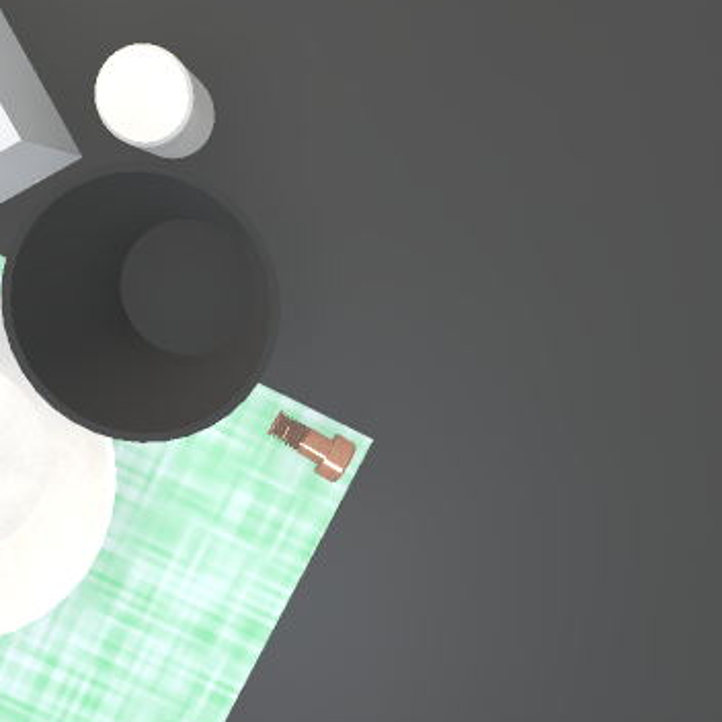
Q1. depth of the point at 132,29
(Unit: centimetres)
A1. 34.4 cm.

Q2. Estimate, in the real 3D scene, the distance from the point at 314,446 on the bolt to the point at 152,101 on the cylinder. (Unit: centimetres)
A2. 14.3 cm.

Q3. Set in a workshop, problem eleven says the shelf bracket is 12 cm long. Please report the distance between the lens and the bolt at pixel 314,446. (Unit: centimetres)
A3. 35.4 cm.

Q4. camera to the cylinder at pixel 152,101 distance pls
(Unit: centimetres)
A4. 29.8 cm.

